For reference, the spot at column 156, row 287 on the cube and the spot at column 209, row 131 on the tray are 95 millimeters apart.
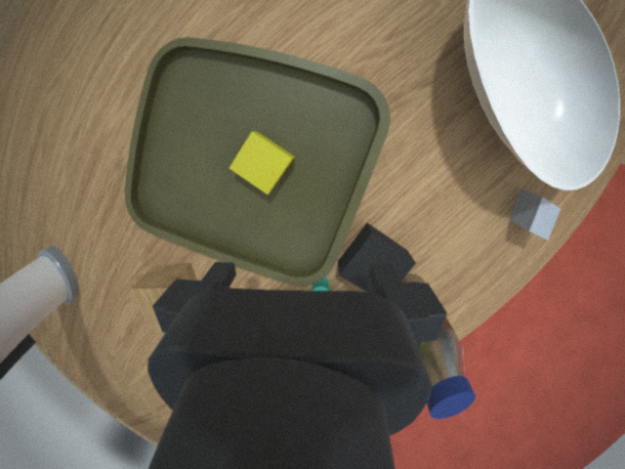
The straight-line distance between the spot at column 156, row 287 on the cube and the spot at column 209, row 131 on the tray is 95 millimeters.
